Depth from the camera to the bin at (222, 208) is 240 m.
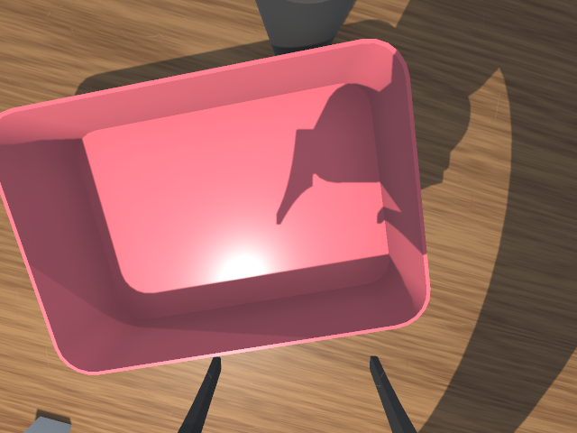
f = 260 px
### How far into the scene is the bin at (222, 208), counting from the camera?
About 236 mm, going by the photo. Is 240 m a typo?

